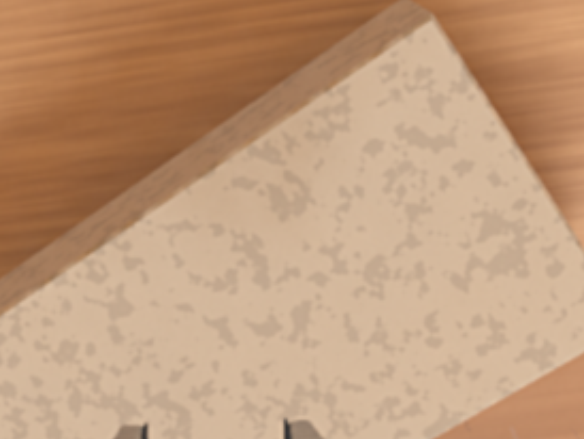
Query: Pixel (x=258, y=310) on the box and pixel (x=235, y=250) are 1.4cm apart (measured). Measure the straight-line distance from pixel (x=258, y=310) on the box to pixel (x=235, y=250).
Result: Measured point to point, pixel (x=258, y=310) on the box and pixel (x=235, y=250) are 1.4cm apart.
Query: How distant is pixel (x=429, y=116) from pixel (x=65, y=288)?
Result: Straight-line distance, pixel (x=65, y=288) to pixel (x=429, y=116): 8.2cm.
